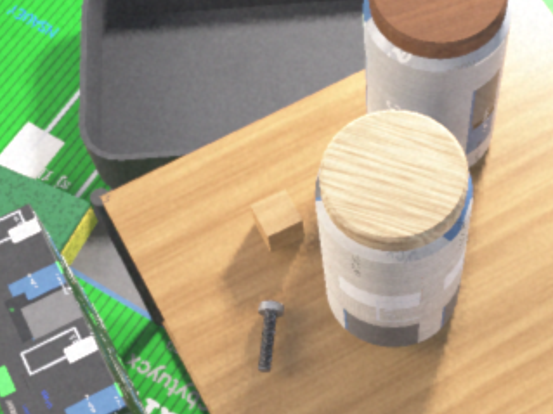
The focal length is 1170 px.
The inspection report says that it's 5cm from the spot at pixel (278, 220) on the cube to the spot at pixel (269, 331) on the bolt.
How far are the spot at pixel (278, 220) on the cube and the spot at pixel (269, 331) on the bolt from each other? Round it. 5cm
